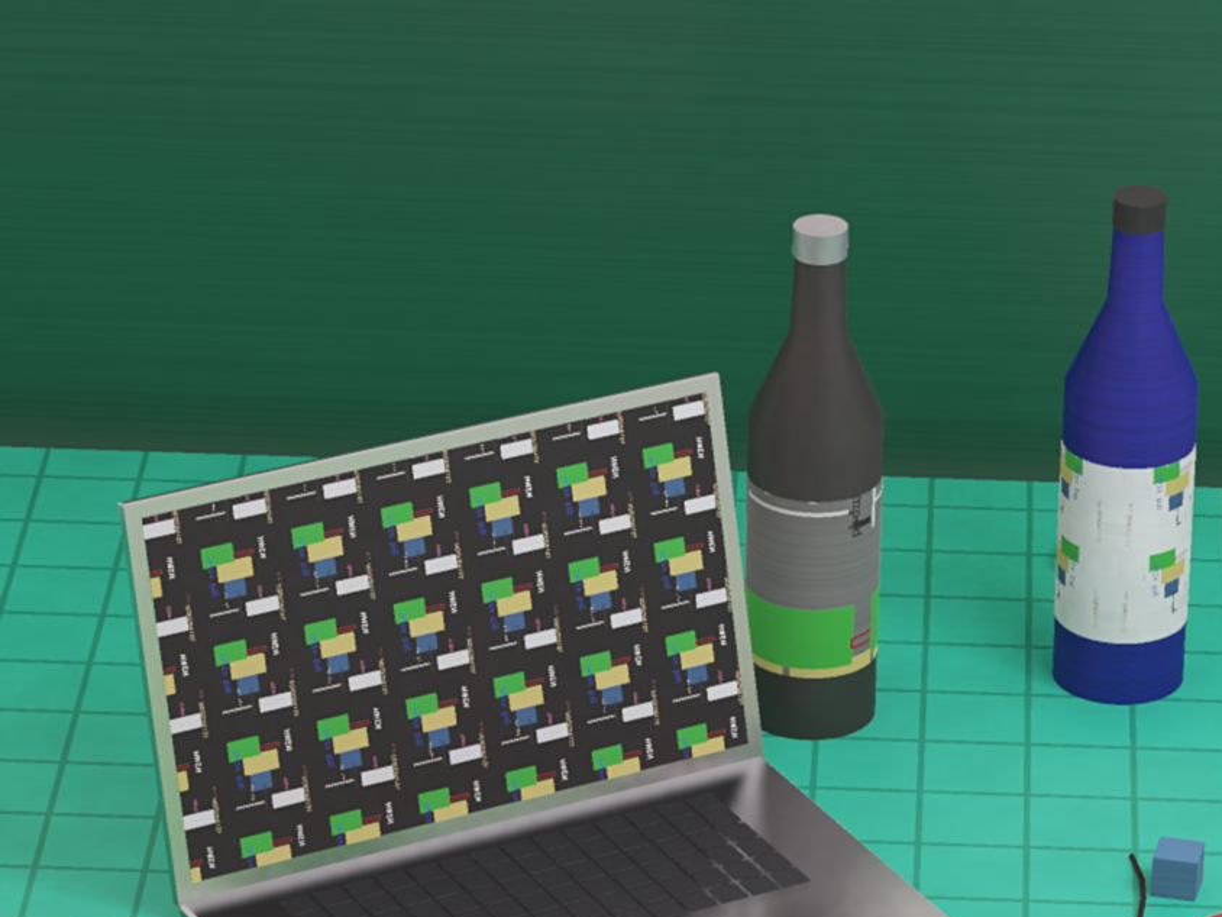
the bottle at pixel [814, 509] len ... 31 centimetres
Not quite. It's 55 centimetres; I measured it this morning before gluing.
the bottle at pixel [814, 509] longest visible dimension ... 55 centimetres
